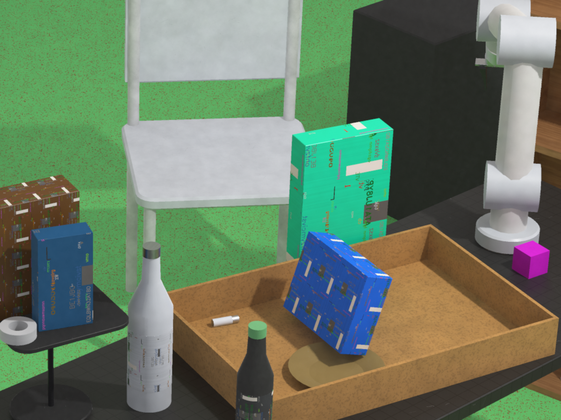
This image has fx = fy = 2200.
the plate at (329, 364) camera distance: 3.9 m
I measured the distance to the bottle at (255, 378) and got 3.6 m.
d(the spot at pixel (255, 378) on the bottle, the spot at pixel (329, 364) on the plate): 0.3 m
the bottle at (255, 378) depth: 3.6 m
